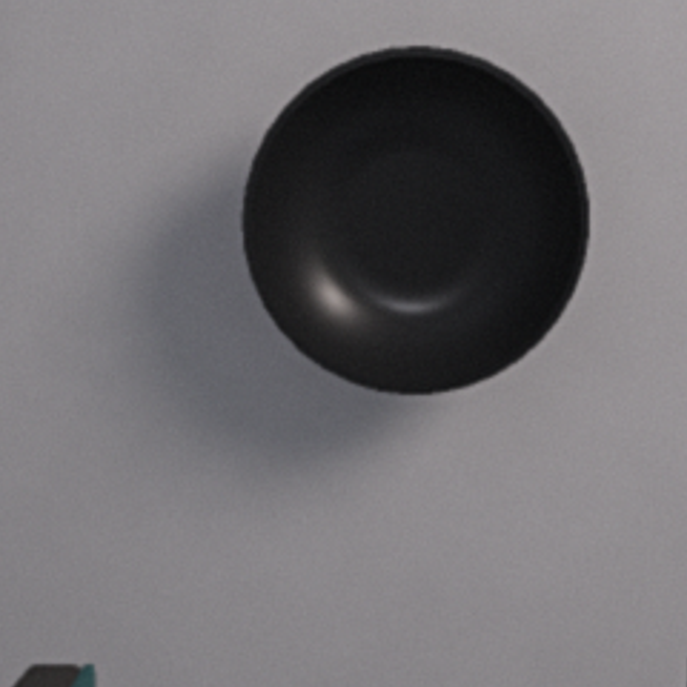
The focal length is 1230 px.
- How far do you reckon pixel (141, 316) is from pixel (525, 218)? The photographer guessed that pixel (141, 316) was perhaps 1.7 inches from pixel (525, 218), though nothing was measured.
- 5.8 inches.
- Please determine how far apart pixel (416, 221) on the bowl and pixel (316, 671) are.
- 7.2 inches.
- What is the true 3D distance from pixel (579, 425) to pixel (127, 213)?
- 7.3 inches.
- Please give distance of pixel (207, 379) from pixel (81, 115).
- 4.2 inches.
